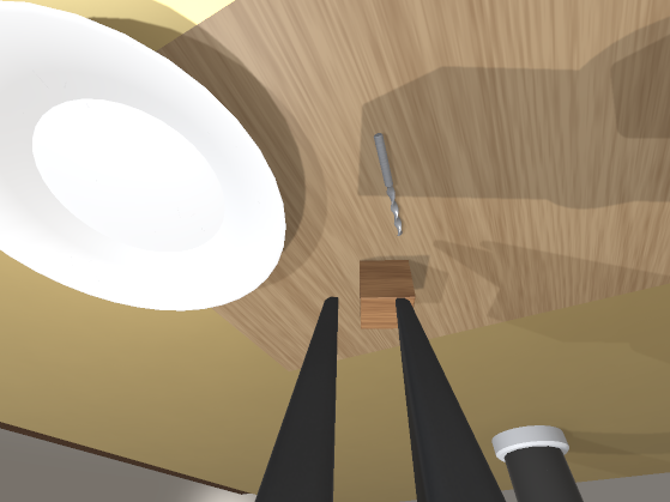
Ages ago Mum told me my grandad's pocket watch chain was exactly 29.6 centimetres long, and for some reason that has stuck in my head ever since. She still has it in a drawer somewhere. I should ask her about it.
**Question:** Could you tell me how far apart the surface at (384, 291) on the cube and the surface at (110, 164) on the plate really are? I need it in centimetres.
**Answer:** 15.4 cm.

